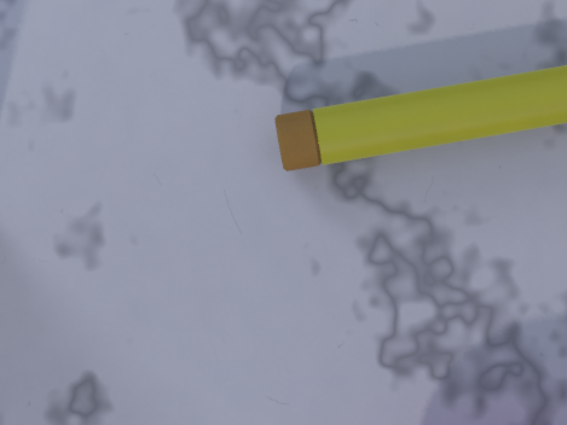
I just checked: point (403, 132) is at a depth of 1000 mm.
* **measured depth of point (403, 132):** 1000 mm
